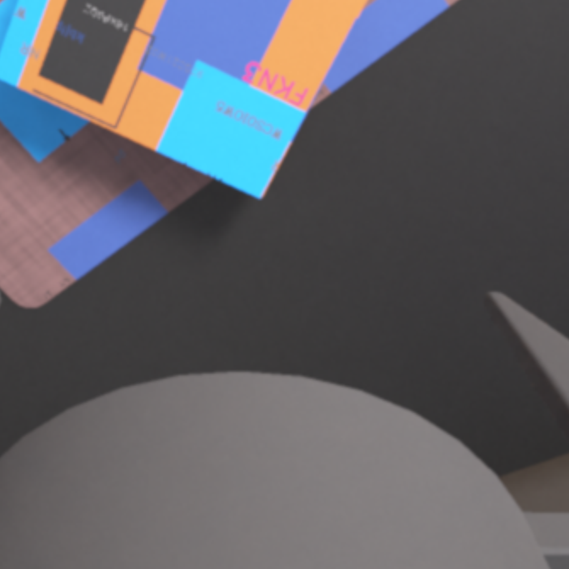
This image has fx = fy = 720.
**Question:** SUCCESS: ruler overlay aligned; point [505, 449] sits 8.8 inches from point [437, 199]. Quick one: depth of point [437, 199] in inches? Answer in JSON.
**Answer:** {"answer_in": 19.6}

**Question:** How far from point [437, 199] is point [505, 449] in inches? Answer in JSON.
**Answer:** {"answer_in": 8.8}

